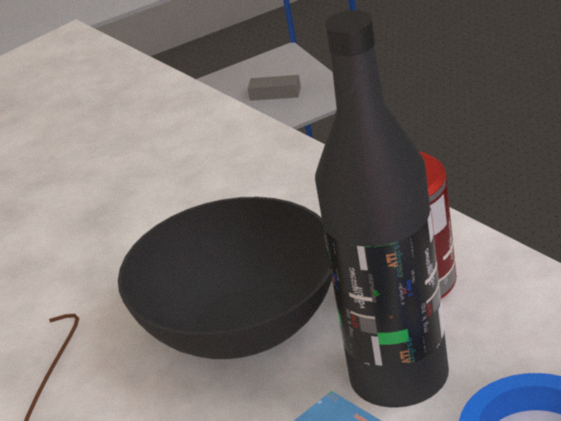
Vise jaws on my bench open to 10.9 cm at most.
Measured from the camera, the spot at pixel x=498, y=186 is 276.6 cm away.
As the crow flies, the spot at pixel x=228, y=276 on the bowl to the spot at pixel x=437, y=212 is 20.2 cm.
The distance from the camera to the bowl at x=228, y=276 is 114.1 cm.
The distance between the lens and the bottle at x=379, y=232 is 90.3 cm.
